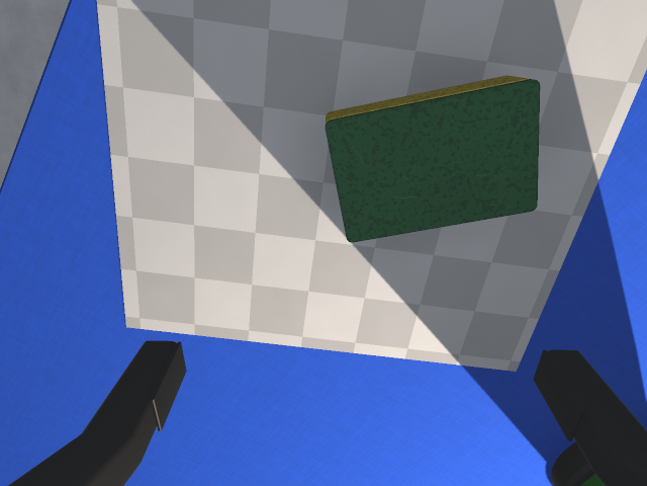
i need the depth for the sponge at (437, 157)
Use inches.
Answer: 7.6 inches.
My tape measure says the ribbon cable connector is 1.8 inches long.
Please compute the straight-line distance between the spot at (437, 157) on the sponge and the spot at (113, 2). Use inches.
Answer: 6.7 inches.
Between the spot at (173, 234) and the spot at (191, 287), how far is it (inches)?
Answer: 1.5 inches.
